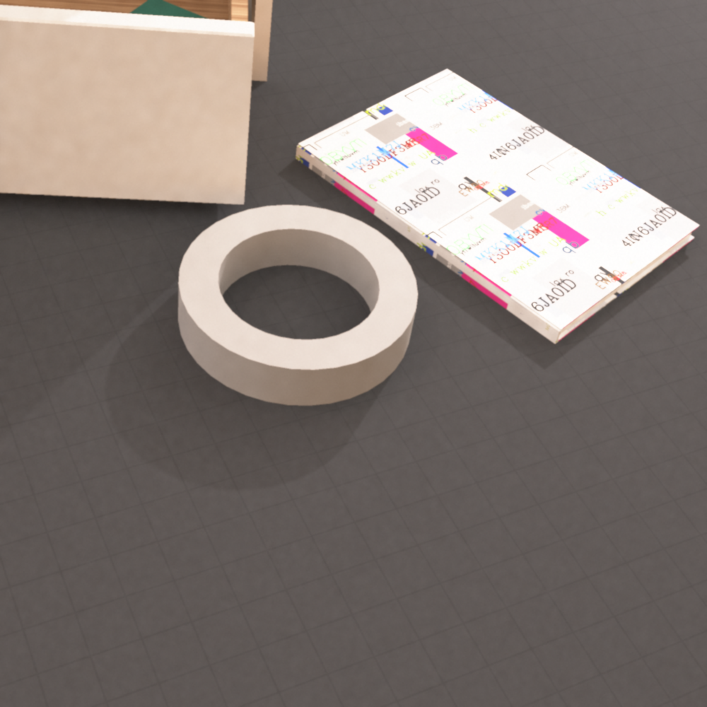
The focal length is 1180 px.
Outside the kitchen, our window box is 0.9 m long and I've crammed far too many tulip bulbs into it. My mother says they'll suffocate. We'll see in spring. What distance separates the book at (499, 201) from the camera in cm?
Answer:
approx. 63.9 cm
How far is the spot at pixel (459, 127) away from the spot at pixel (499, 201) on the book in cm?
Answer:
approx. 6.7 cm
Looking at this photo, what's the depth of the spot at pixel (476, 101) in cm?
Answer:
approx. 70.2 cm
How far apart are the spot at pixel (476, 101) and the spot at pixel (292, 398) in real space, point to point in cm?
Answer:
approx. 26.1 cm
